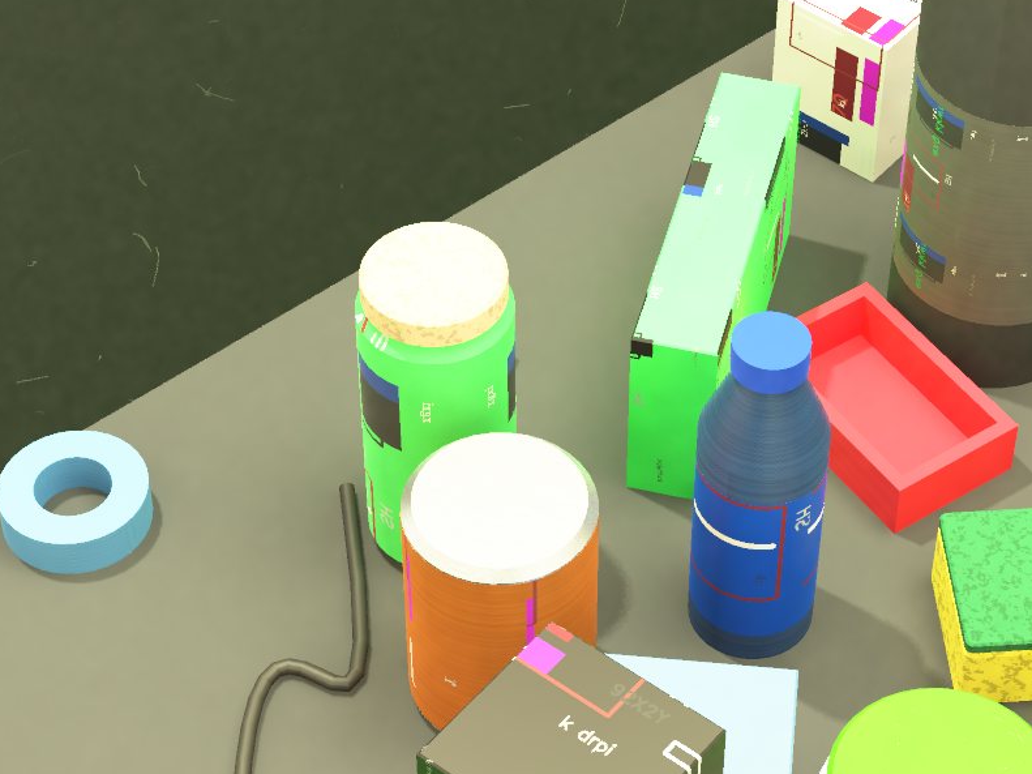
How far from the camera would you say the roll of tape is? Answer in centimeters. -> That's 118.6cm.
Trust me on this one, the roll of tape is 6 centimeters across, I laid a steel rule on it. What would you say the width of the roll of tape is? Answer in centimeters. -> 6cm
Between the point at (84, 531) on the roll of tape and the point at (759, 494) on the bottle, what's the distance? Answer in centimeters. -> 28.6cm
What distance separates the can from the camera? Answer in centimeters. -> The camera is 107cm from the can.
